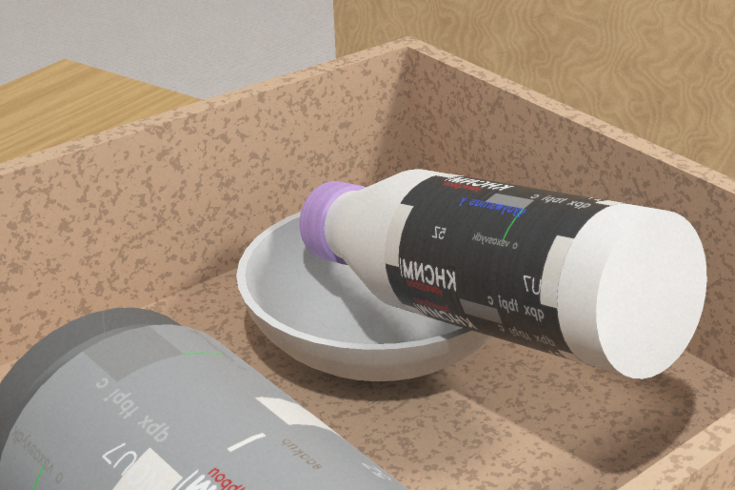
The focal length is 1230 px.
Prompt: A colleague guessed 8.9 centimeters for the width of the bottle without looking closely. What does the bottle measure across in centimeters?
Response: 4.8 centimeters

